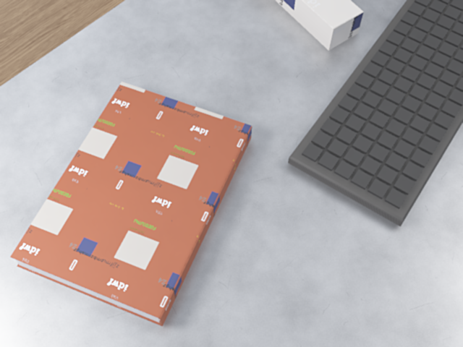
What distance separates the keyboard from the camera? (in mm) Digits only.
662
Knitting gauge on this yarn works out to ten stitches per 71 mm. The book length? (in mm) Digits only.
221
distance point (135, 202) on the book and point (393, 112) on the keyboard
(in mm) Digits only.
288
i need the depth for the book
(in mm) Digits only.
596
